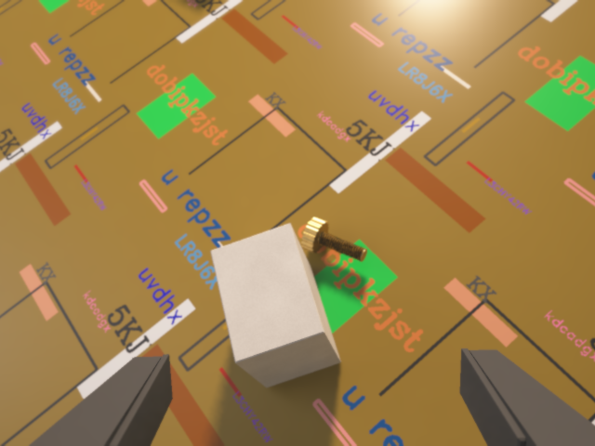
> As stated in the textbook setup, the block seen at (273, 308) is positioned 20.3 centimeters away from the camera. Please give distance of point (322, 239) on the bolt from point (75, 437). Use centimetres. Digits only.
17.4
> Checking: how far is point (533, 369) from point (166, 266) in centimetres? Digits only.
16.9
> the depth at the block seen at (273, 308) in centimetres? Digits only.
20.3
